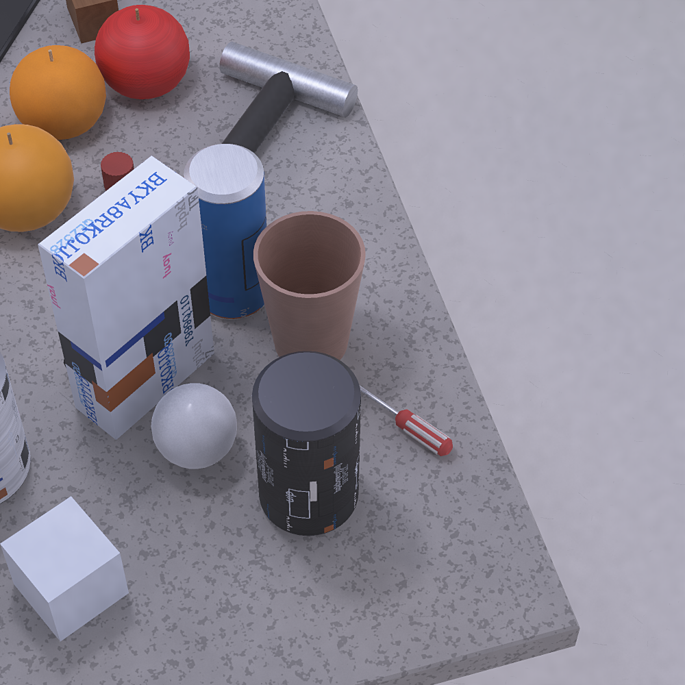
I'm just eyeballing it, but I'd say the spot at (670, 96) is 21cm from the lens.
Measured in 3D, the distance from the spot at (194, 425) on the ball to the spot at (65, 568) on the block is 12.7cm.
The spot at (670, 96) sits 234.3cm from the camera.
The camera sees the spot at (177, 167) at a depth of 124.7cm.
